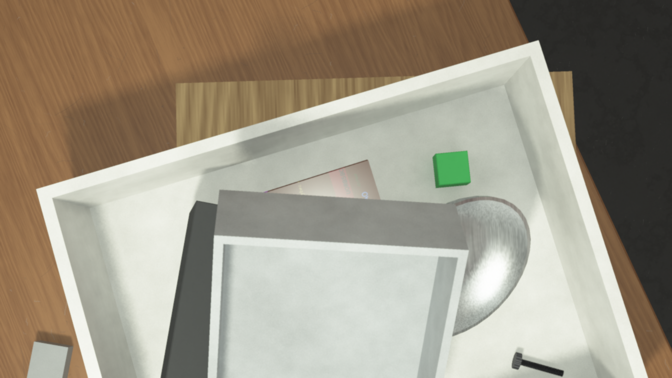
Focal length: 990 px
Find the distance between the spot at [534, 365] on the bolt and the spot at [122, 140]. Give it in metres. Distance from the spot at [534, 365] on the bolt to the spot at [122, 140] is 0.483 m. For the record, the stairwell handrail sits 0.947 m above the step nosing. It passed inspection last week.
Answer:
0.483 m
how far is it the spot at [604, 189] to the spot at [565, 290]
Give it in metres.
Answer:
roughly 1.059 m
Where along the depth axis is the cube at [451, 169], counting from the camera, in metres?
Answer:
roughly 0.998 m
